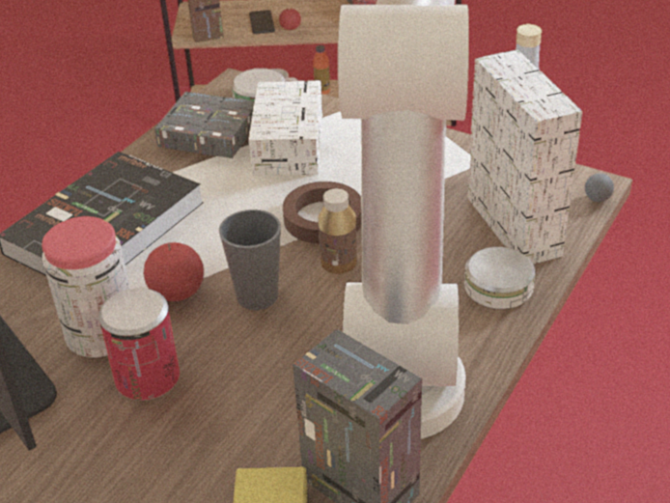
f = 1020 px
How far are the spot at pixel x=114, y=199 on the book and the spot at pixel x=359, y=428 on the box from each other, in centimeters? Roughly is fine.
61 cm
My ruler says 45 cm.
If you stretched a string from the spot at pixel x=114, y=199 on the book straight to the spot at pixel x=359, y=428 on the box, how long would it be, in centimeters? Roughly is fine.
45 cm
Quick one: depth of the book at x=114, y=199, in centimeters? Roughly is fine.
103 cm
